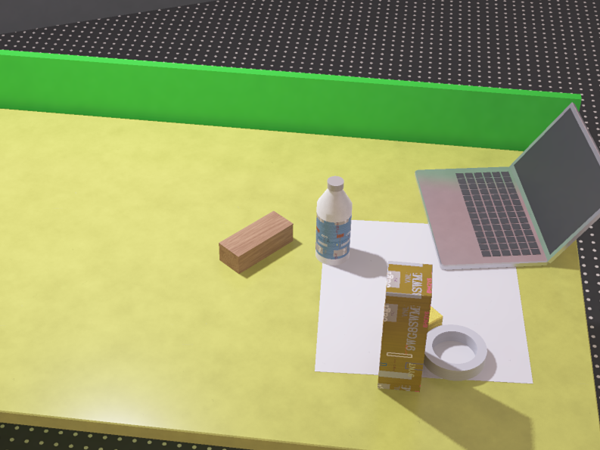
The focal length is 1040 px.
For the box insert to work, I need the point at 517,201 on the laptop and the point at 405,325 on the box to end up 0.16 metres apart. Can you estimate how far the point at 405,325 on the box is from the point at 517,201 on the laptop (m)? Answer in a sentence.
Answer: Between the point at 517,201 on the laptop and the point at 405,325 on the box, the distance is 0.58 metres.
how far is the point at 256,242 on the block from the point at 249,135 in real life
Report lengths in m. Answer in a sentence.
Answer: From the point at 256,242 on the block to the point at 249,135 it is 0.42 metres.
